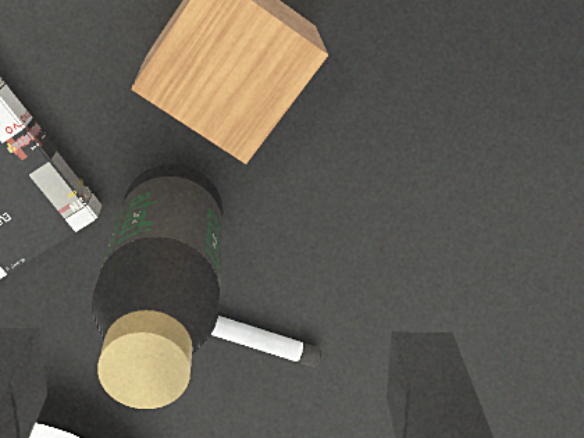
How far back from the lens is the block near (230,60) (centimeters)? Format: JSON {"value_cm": 28.3}
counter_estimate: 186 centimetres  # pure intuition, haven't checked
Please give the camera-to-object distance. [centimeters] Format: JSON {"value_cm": 28.3}
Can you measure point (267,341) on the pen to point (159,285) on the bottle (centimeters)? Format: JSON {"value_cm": 13.1}
